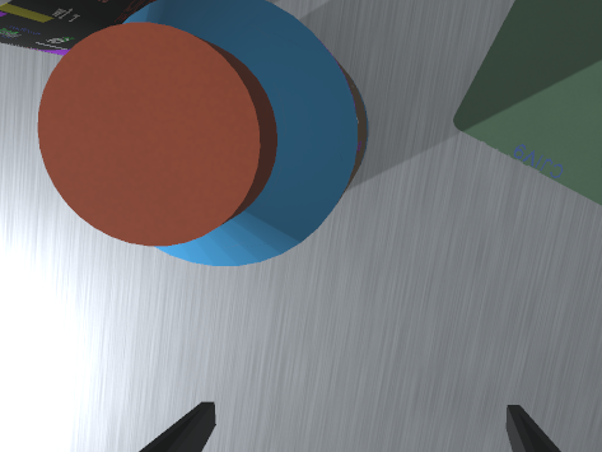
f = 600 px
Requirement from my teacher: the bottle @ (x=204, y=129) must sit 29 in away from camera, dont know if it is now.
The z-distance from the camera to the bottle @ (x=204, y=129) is 3.3 in.
